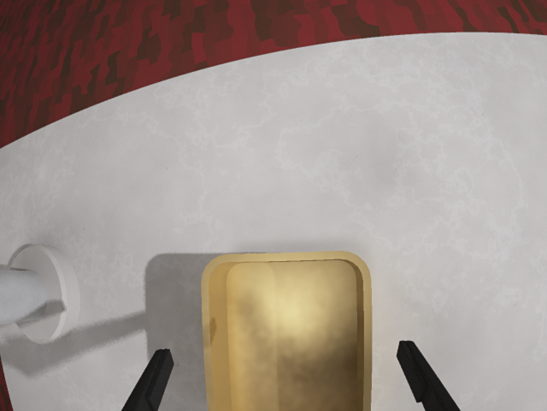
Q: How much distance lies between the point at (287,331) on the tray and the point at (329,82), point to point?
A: about 18.5cm
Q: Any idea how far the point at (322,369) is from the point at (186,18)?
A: about 153.1cm
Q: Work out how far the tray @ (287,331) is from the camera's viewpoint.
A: about 20.2cm
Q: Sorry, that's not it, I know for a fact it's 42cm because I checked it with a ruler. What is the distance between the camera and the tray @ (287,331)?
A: 42cm
